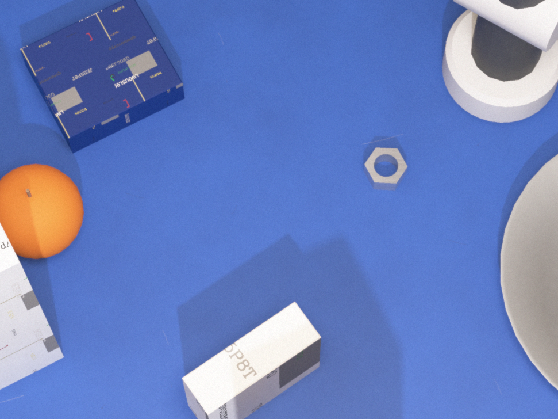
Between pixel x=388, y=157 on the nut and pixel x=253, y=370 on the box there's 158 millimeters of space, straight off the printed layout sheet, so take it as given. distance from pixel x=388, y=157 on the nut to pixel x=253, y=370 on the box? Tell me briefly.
The distance from pixel x=388, y=157 on the nut to pixel x=253, y=370 on the box is 158 millimeters.

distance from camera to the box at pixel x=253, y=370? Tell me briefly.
The z-distance from the camera to the box at pixel x=253, y=370 is 829 millimeters.

